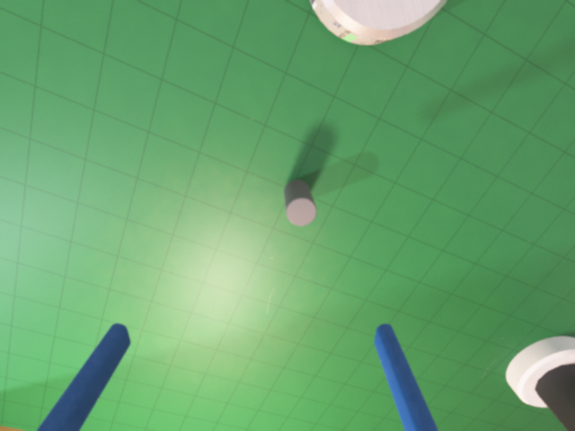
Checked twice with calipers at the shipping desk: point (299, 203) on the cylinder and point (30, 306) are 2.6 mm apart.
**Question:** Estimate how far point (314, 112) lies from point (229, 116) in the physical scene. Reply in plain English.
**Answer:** Close to 61 mm.

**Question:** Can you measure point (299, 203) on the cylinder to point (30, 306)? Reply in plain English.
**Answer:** About 269 mm, going by the photo. Is 2.6 mm a typo?

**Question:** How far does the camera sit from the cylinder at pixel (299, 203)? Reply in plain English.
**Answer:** About 196 mm from the camera.

